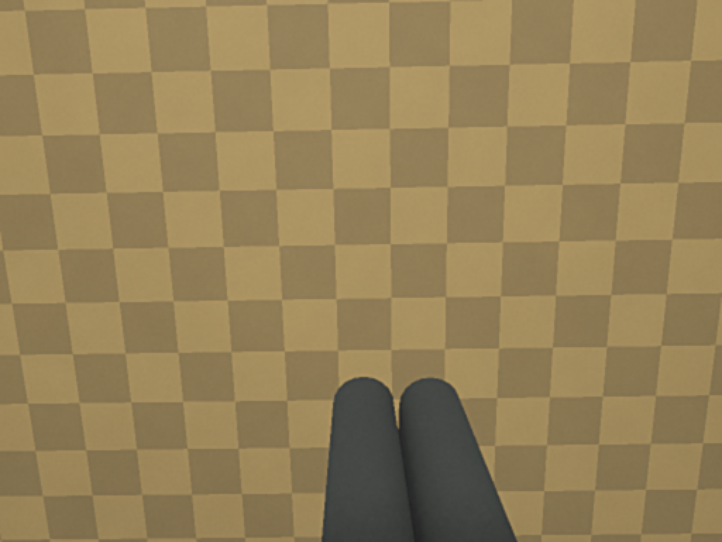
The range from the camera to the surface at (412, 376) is 34.9 centimetres.
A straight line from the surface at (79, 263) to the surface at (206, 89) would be 12.8 centimetres long.
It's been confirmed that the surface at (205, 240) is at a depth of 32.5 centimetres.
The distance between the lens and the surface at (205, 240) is 32.5 centimetres.
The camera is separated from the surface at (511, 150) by 31.2 centimetres.
